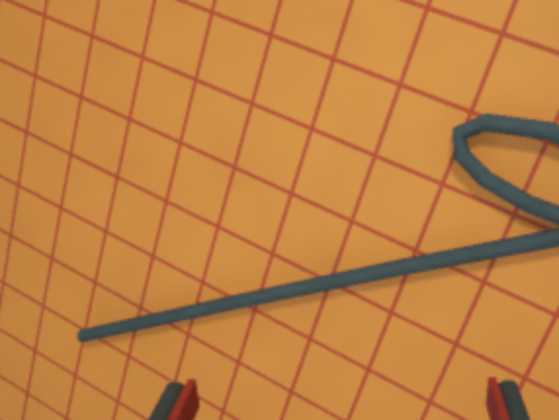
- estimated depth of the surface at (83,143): 10.6 in
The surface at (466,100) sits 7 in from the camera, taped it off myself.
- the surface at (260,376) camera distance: 9.6 in
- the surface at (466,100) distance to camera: 7 in
